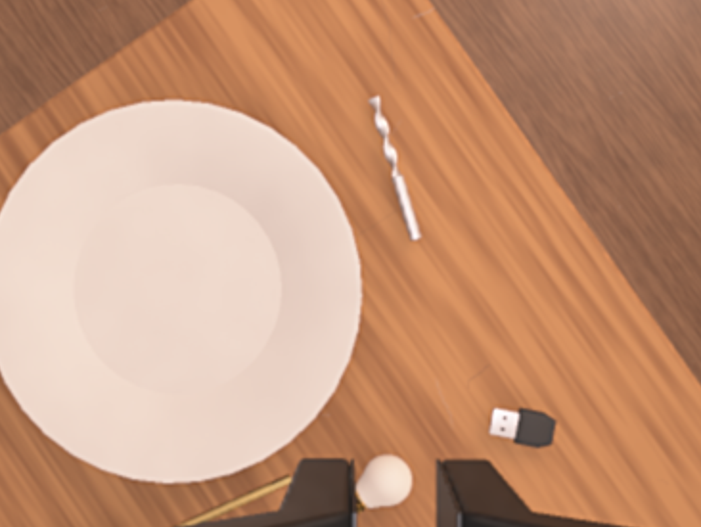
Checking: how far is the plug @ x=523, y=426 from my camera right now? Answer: roughly 454 millimetres
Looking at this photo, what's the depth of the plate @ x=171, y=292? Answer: roughly 462 millimetres
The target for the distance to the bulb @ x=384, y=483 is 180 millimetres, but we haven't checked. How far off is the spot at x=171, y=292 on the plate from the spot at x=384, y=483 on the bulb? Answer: roughly 135 millimetres
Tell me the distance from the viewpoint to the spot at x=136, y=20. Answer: roughly 1272 millimetres
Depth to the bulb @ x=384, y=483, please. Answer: roughly 443 millimetres
